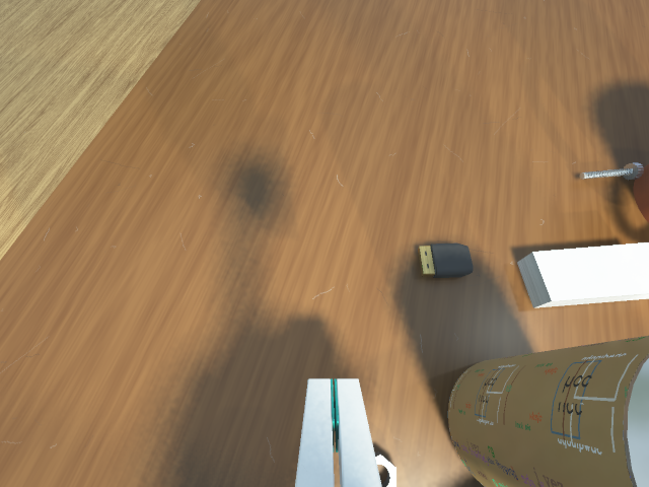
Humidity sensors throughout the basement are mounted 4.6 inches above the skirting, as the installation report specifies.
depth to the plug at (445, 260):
7.7 inches.
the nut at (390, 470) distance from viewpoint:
6 inches.
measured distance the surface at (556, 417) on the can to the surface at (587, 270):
5.4 inches.
